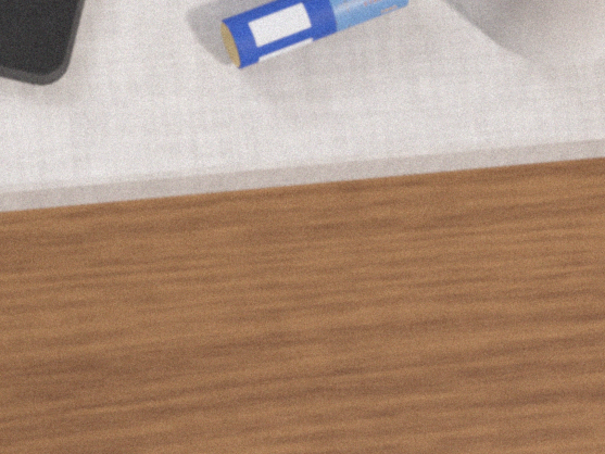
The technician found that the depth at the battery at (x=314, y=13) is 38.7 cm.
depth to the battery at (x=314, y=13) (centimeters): 38.7
